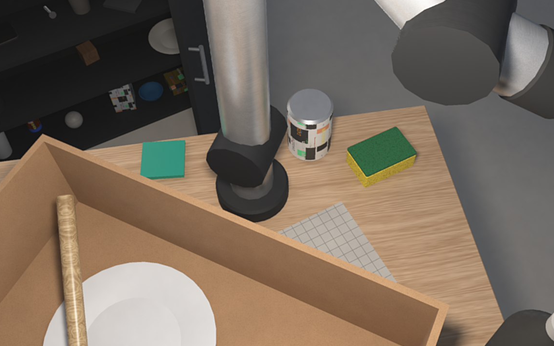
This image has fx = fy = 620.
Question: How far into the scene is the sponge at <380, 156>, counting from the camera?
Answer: ~39.6in.

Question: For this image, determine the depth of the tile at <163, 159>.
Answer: ~41.4in.

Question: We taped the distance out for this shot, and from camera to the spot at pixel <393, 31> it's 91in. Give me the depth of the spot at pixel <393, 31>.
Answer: 91in.

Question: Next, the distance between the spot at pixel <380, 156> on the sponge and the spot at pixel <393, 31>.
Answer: ~56.4in.

